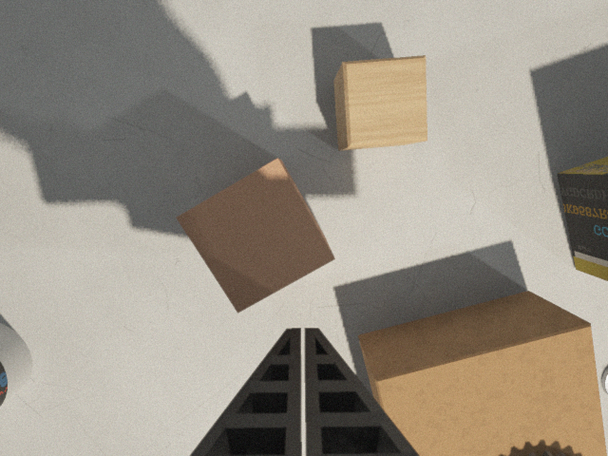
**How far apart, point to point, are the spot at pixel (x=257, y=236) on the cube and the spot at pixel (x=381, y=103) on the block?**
2.5 inches

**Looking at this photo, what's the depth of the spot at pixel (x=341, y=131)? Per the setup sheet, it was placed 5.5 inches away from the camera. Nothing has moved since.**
5.5 inches

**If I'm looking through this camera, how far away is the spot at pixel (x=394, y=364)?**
5.5 inches

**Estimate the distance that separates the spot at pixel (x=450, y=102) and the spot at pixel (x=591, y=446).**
6.1 inches

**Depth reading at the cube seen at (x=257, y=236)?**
4.7 inches

